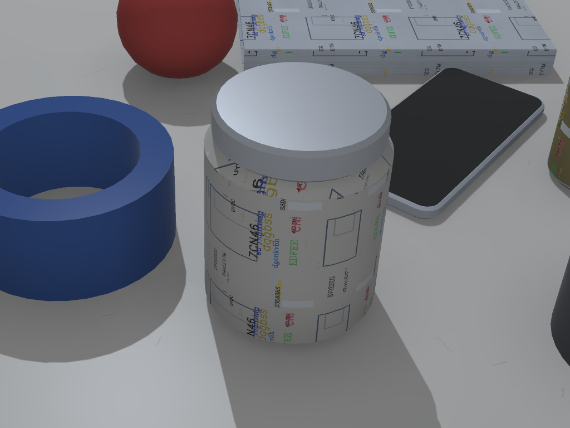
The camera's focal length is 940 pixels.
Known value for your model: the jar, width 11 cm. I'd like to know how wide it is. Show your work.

True span = 11.0 cm, as given
No estimate is needed, so the answer is 11.0 cm.
